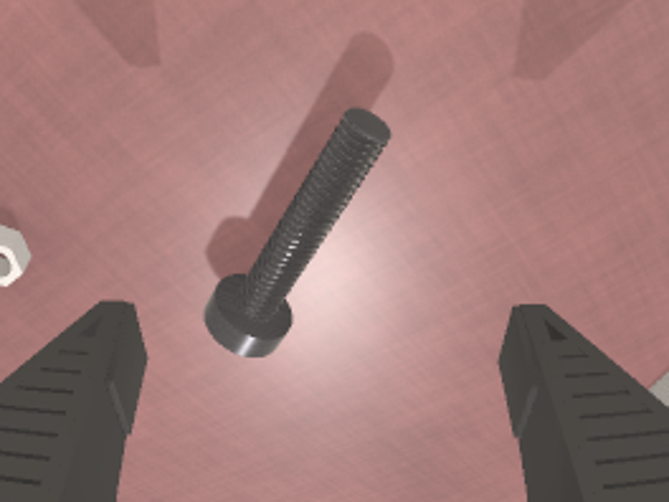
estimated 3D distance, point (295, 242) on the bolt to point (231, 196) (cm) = 2
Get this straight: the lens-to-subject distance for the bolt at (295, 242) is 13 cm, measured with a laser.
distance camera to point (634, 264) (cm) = 15
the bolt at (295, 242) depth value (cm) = 13
